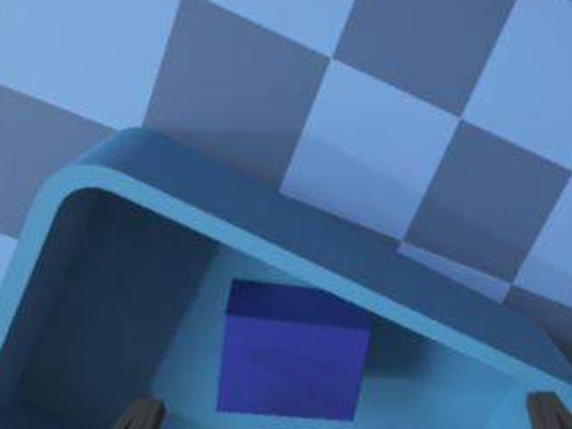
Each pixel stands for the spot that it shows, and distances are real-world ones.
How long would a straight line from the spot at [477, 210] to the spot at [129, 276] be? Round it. 4 inches.
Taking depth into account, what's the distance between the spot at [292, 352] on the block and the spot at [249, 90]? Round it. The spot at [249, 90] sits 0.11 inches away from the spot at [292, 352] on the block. 0.11 inches can't be right. It looks like about 3 inches.
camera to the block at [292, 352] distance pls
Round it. 7 inches.
